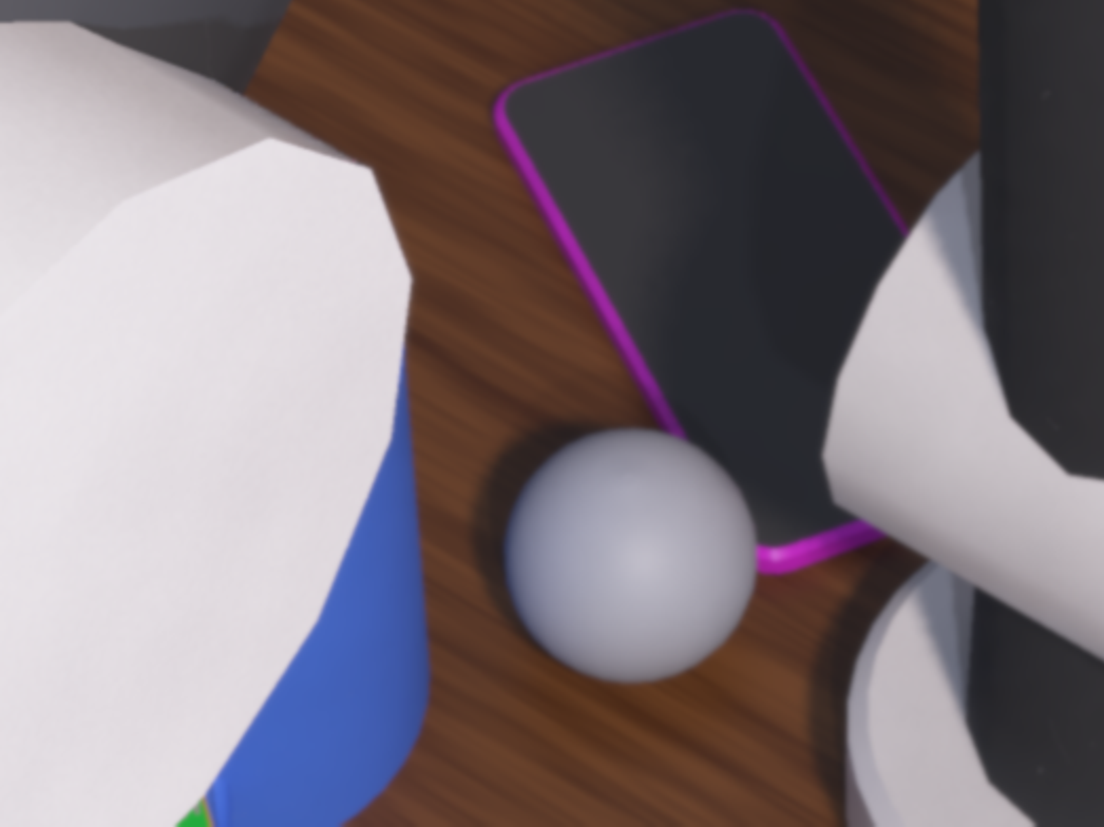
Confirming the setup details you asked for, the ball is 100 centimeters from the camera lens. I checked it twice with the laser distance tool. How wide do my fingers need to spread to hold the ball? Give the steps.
Distance = 100.0 cm (from the question)
Opposite edges: (535, 476), (726, 635)
Apparent span = sqrt((726 - 535)^2 + (635 - 476)^2) = 249 px
Focal length ≈ 4880 px
True span = distance * apparent span / focal length = 100.0 * 249 / 4880 = 5.1 cm
